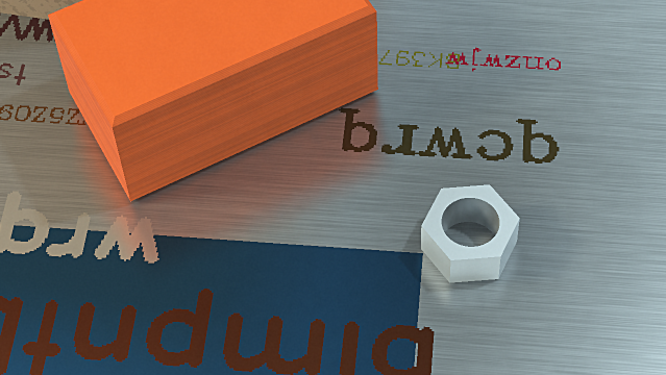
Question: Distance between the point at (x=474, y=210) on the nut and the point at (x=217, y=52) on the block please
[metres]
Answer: 0.058 m

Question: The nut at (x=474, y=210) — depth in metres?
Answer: 0.302 m

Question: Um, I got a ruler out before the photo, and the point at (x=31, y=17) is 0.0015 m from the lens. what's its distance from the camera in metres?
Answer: Roughly 0.339 m. The 0.0015 m figure must have the wrong number or unit.

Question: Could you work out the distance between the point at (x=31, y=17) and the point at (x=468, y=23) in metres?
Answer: 0.094 m

